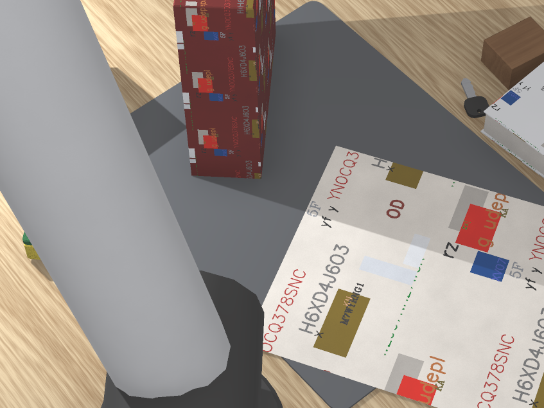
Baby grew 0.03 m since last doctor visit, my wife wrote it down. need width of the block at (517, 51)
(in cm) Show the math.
Distance: about 130.9 cm
Endpoints: (489, 70), (541, 27)
Apparent span = sqrt((541 - 489)^2 + (70 - 27)^2) = 67 px
Focal length: about 1490 px
True span = distance * apparent span / focal length = 130.9 * 67 / 1490 = 5.9 cm
